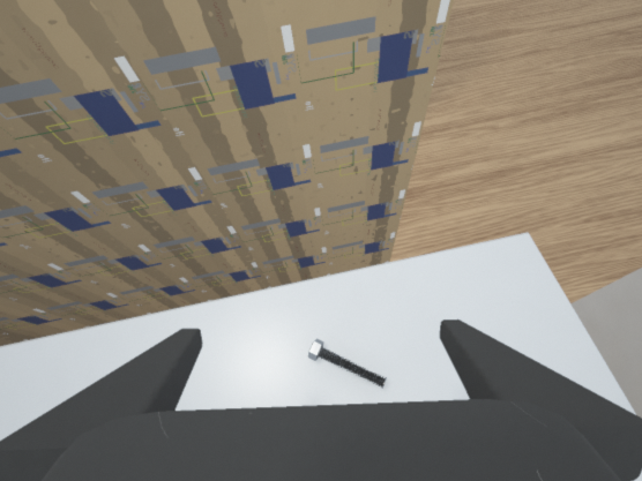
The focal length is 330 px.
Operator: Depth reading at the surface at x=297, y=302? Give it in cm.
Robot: 25.6 cm
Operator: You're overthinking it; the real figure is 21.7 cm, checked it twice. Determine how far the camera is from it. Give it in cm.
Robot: 21.7 cm
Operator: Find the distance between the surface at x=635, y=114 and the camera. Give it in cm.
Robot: 121.8 cm
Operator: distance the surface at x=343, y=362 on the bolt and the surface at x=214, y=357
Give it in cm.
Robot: 8 cm
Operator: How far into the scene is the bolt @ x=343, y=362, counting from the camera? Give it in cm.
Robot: 19.1 cm
